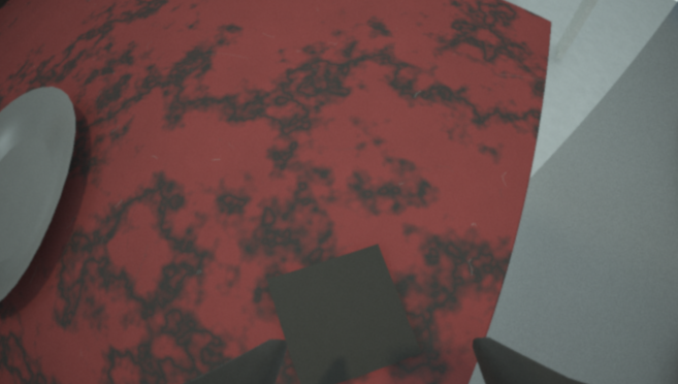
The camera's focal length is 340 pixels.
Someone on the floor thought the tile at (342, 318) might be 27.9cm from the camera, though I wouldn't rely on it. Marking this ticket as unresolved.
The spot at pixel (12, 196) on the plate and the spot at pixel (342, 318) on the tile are 31.1cm apart.
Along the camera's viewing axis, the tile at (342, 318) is 17.9cm out.
